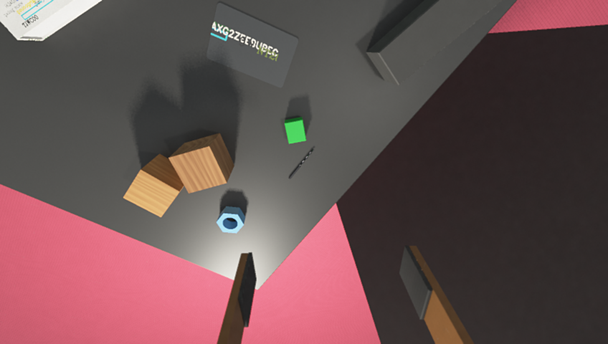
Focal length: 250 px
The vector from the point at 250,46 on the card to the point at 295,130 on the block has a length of 100 millimetres.
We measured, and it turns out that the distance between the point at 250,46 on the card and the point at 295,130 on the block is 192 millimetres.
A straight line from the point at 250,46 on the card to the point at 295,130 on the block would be 192 millimetres long.
